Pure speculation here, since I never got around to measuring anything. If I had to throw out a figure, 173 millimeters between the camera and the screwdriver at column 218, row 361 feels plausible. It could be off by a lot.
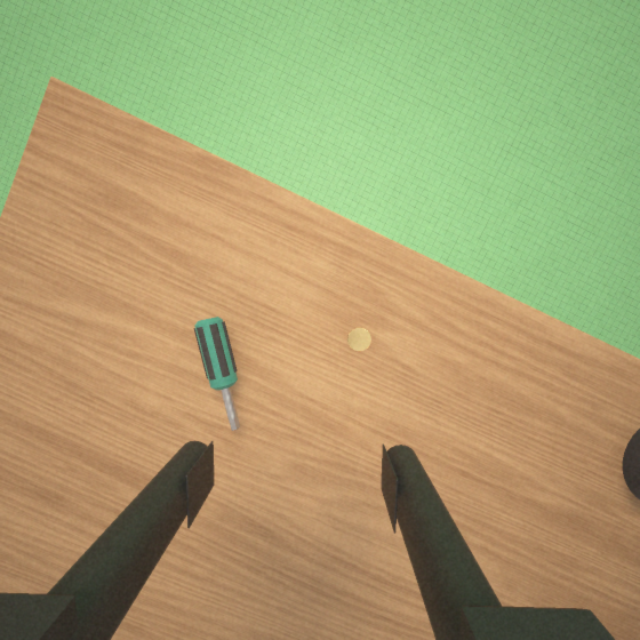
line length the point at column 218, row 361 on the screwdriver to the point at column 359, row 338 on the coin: 116 millimeters
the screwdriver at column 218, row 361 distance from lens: 216 millimeters
